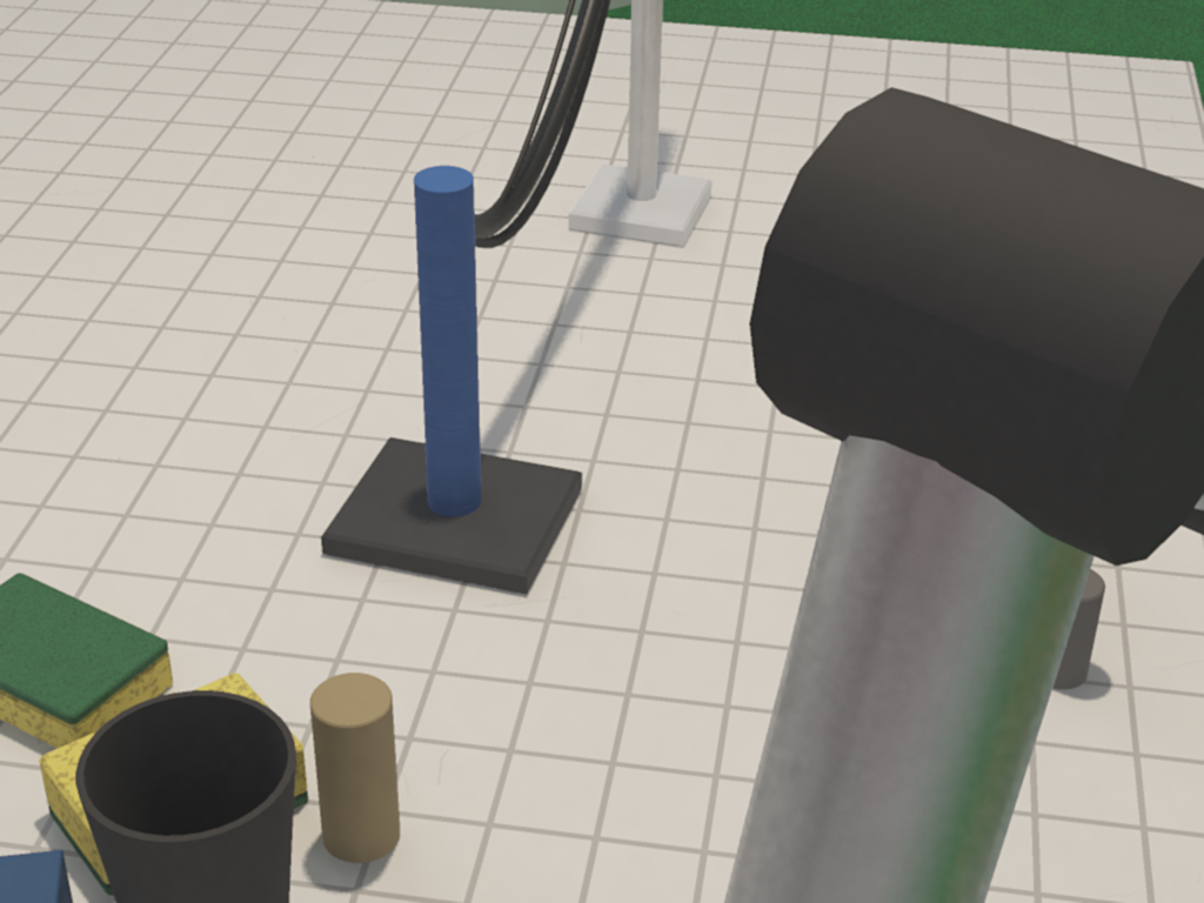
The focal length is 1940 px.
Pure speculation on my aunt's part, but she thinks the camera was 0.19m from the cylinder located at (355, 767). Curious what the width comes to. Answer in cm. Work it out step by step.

Depth ≈ 81.5 cm
Edge pixels: (316, 770), (395, 764)
Apparent span = √((395 - 316)² + (770 - 764)²) = 79 px
Physical span = depth × apparent span / focal length = 81.5 × 79 / 1940 = 3.3 cm
